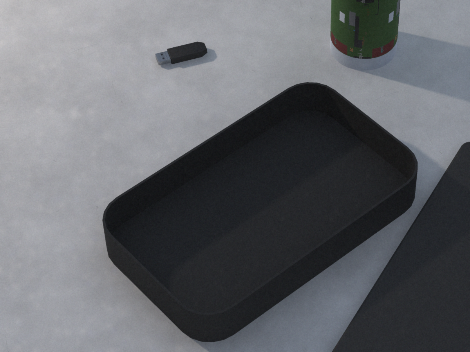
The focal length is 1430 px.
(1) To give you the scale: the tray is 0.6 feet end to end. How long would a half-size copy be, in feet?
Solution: That comes to 0.3 feet.
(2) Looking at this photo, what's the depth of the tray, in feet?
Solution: The depth is 2.9 feet.
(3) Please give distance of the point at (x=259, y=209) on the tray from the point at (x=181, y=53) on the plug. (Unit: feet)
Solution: It comes to 0.5 feet.
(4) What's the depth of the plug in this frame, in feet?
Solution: 3.2 feet.
